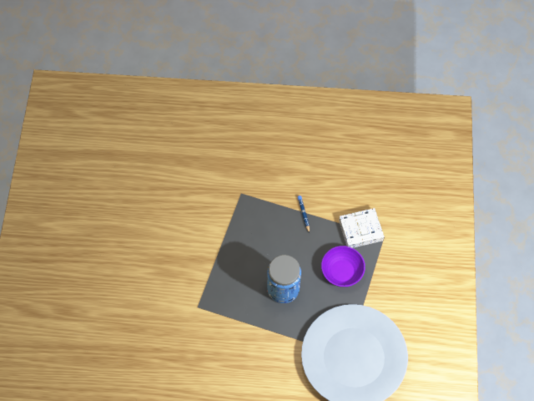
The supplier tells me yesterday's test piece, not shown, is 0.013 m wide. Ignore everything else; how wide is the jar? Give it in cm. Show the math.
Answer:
Depth ≈ 229.8 cm
Edges: (267, 279), (299, 279)
Size in pixels = 299 - 267 = 32 px
Focal length ≈ 990 px
True size = depth × size in pixels / focal length = 229.8 × 32 / 990 = 7.4 cm
